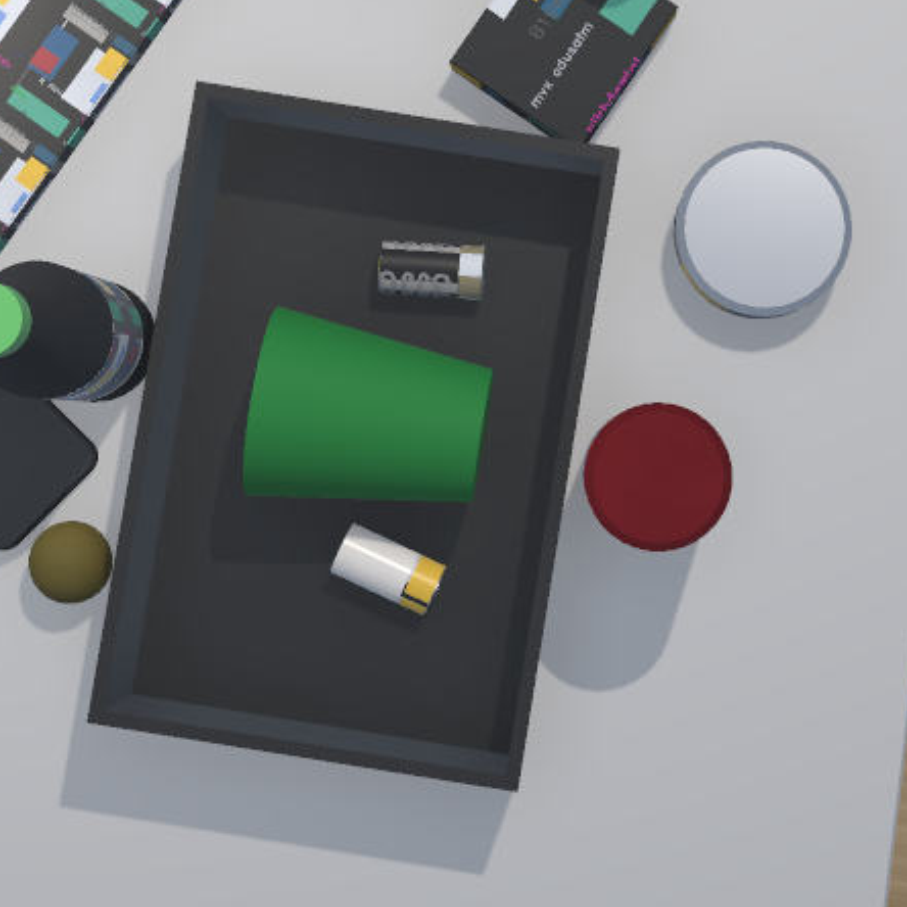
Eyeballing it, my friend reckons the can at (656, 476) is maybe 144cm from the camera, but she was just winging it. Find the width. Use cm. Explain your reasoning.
Distance ≈ 107.5 cm
Endpoints: (592, 509), (723, 443)
Size in pixels = √((723 − 592)² + (509 − 443)²) = 147 px
Focal length ≈ 2430 px
Real size = distance × size in pixels / focal length = 107.5 × 147 / 2430 = 6.5 cm
